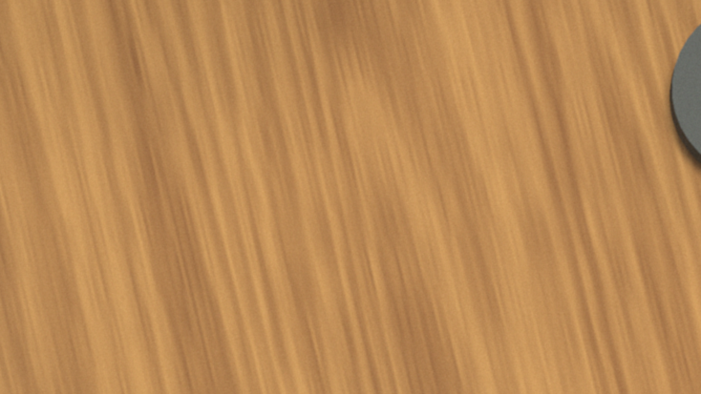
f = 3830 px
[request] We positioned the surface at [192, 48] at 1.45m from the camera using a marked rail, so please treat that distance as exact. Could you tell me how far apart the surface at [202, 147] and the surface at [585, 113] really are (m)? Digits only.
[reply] 0.15
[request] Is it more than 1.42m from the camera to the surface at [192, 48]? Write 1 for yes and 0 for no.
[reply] 1
